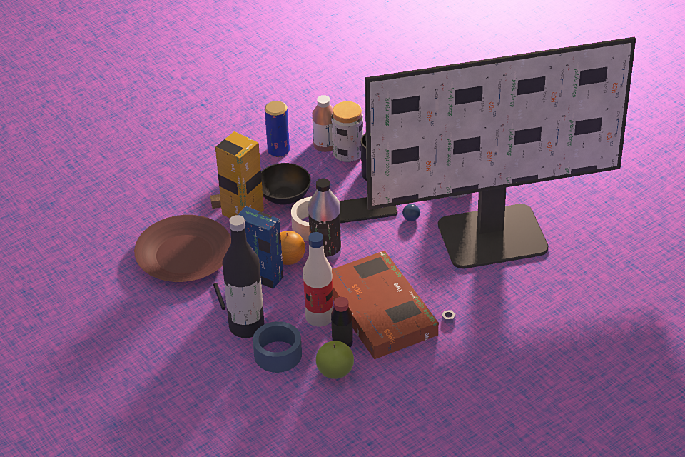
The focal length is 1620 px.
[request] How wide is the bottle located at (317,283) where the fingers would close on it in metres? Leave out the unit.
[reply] 0.06
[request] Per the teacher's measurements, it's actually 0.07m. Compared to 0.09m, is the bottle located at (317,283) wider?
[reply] no
